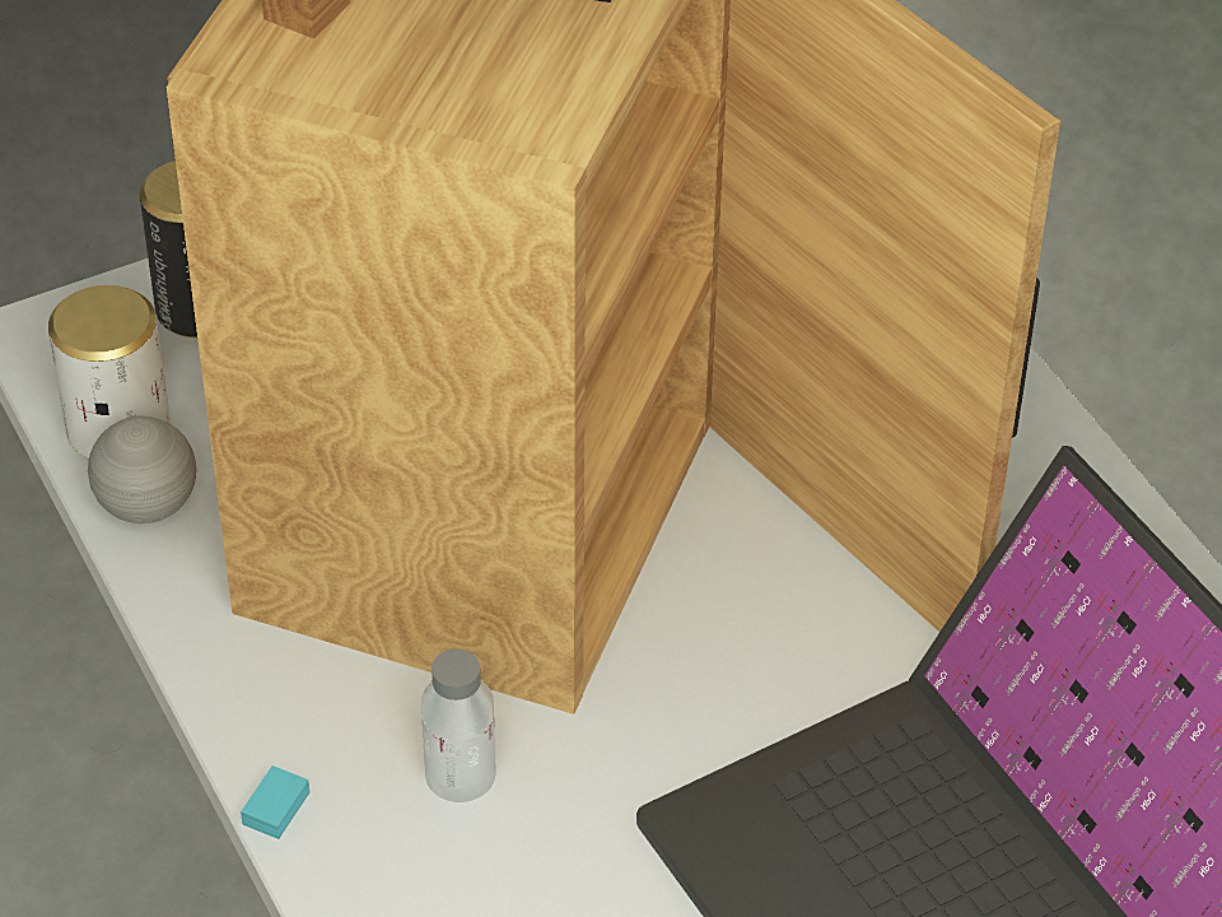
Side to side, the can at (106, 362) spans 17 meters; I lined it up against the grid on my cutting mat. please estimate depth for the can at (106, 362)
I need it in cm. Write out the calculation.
17 meters can't be right, so I'll go by the picture.
Actual size: about 7.3 cm
Edges: (56, 378), (161, 359)
Size in pixels = sqrt((161 - 56)^2 + (378 - 359)^2) = 107 px
Focal length: about 3070 px
Depth = focal length * actual size / size in pixels = 3070 * 7.3 / 107 = 209.4 cm
